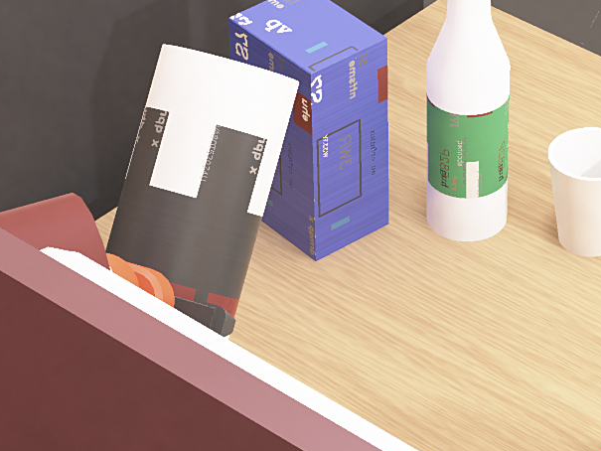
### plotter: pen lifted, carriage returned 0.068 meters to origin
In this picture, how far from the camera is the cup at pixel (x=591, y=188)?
Approximately 2.16 meters.

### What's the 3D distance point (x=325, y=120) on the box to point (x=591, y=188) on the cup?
Approximately 0.2 meters.

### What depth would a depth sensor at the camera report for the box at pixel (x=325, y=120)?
Approximately 2.14 meters.

